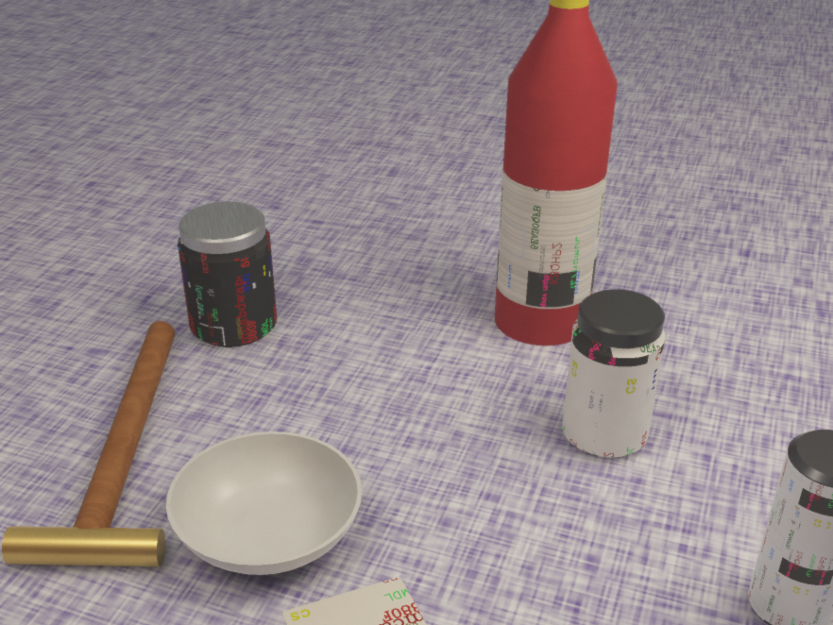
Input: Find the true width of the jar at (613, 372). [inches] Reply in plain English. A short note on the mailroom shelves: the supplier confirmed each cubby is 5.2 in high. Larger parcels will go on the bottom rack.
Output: 2.6 in wide.
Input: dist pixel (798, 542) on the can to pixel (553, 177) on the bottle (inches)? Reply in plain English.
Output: Roughly 14.1 in.
